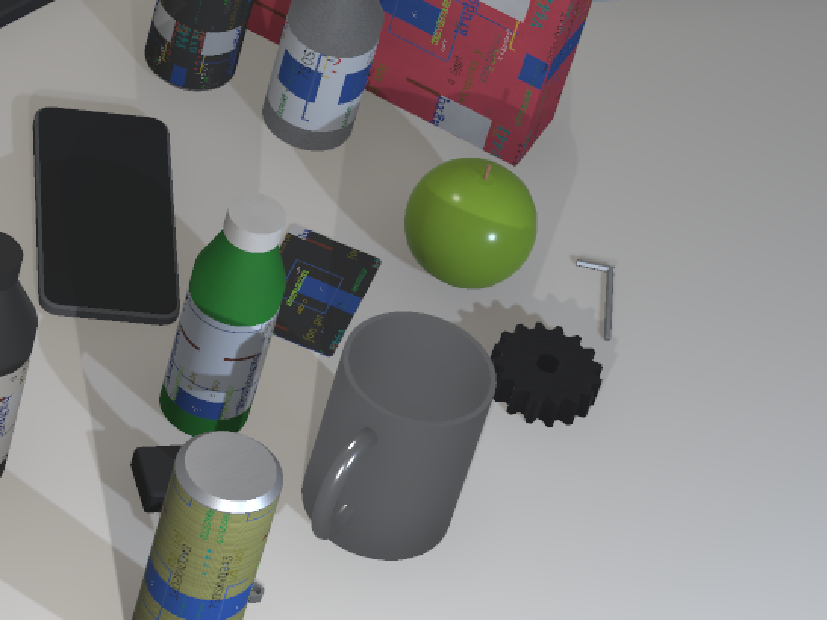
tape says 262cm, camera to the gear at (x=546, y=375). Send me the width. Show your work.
Depth ~ 262.0 cm (given)
Edge pixels: (496, 375), (599, 375)
Span in pixels = 599 - 496 = 103 px
Focal length ~ 4390 px
Physical span = depth * span in pixels / focal length = 262.0 * 103 / 4390 = 6.1 cm
